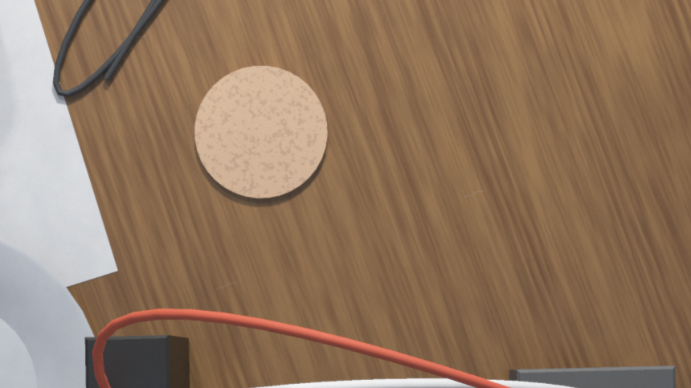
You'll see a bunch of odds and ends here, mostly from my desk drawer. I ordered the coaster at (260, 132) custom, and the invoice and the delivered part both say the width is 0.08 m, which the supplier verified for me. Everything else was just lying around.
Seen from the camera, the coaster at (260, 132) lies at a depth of 1.26 m.
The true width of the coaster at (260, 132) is 0.08 m.
